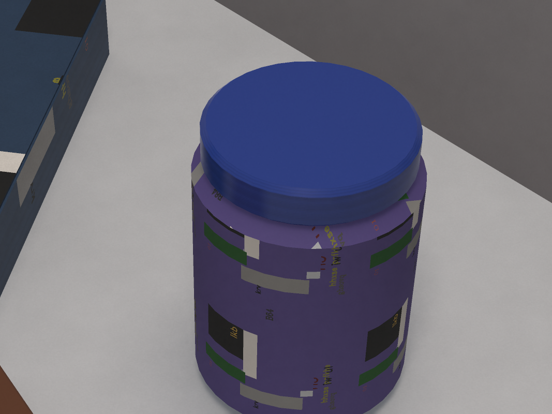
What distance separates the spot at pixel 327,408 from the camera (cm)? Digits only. 45.9
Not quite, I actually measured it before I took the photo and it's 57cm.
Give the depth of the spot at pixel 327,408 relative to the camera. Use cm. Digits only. 57
